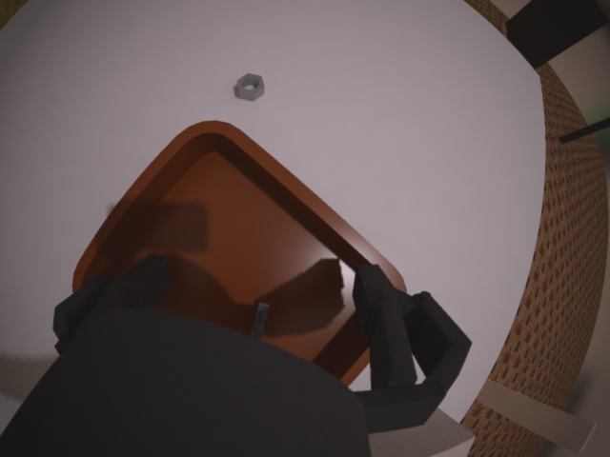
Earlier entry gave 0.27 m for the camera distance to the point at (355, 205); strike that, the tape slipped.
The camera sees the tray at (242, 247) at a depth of 0.13 m.
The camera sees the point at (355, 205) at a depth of 0.15 m.
